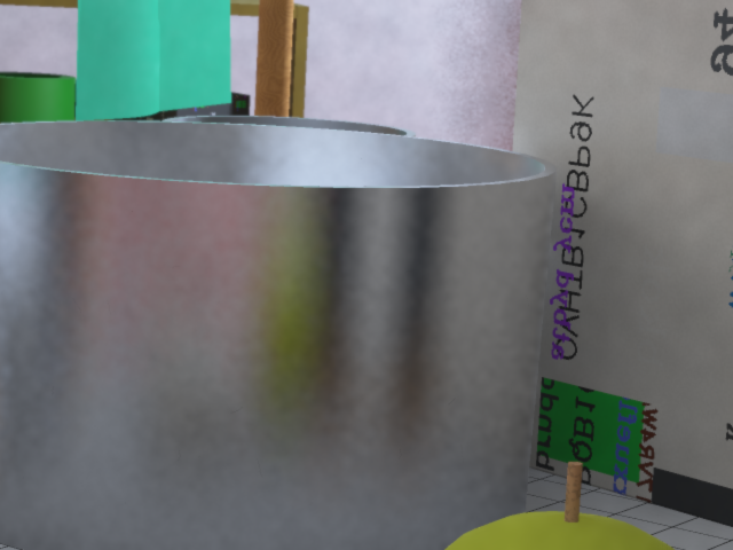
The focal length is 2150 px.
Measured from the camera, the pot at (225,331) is 0.506 m away.
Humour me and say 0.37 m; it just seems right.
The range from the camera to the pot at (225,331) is 0.506 m.
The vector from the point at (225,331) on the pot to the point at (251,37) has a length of 2.883 m.
